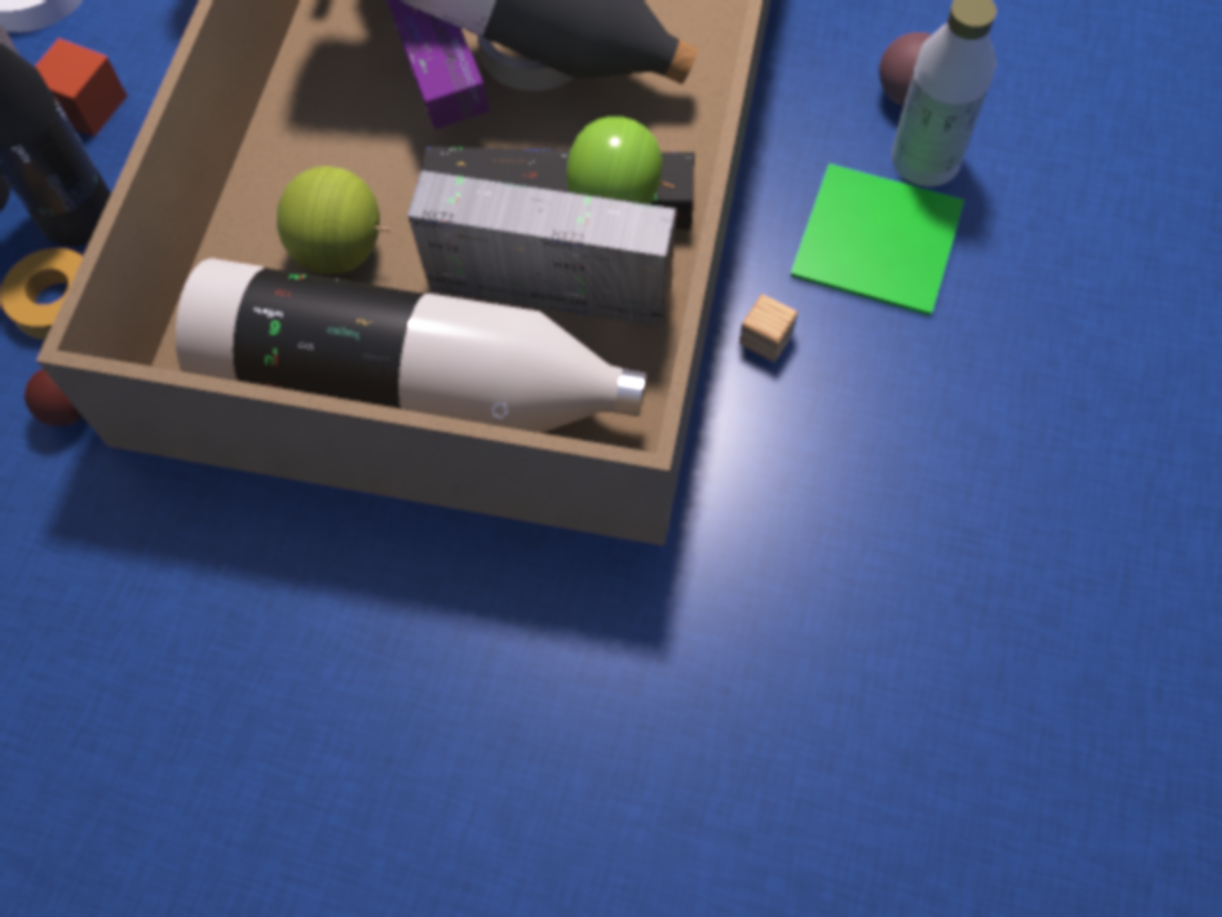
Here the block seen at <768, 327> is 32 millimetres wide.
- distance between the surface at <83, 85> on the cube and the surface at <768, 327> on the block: 554 millimetres
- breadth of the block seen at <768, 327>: 32 millimetres
